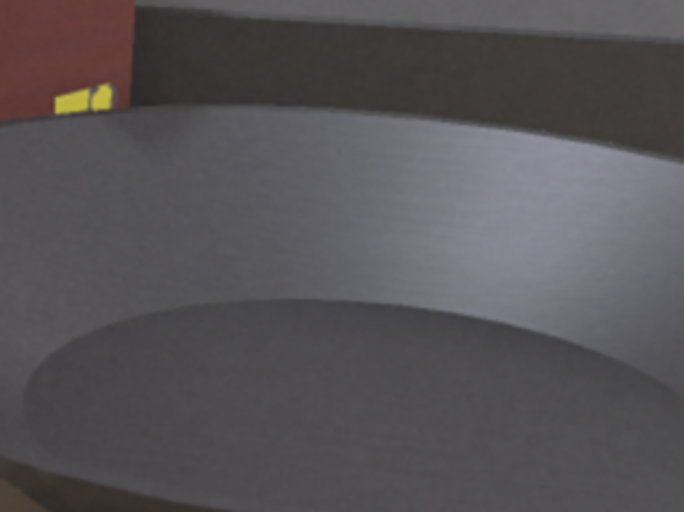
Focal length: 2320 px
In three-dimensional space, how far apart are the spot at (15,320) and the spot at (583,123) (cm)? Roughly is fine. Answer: Roughly 13 centimetres.
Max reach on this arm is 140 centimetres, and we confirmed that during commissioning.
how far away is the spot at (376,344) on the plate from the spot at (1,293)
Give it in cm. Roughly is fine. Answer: Roughly 5 centimetres.
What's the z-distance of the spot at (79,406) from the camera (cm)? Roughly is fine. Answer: Roughly 28 centimetres.
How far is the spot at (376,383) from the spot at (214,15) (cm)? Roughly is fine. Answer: Roughly 11 centimetres.
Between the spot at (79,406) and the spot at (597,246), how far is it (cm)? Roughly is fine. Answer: Roughly 9 centimetres.
